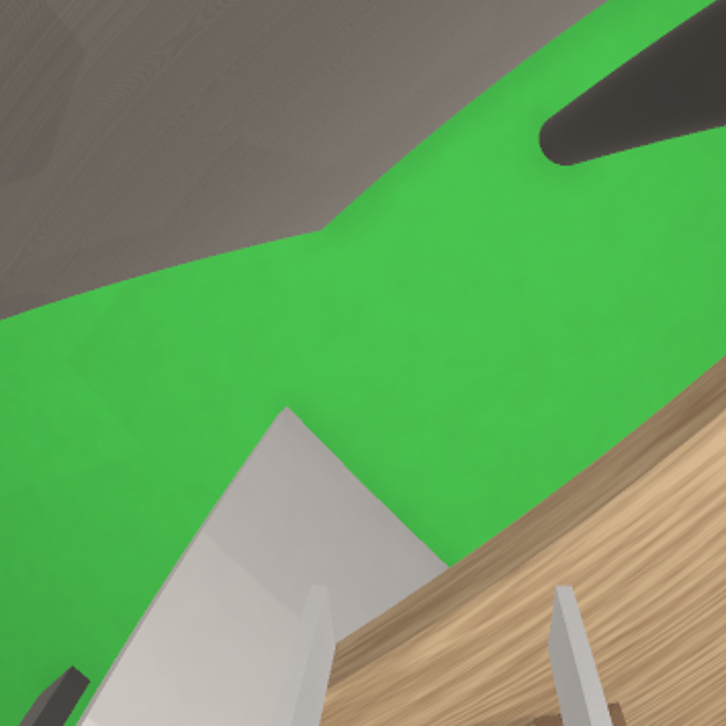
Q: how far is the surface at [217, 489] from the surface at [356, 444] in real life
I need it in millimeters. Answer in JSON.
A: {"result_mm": 304}
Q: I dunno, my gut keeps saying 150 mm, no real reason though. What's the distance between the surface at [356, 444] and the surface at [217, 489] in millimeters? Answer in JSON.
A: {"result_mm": 304}
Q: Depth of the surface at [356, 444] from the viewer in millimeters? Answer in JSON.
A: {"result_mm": 1079}
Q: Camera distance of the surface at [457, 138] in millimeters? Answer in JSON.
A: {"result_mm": 918}
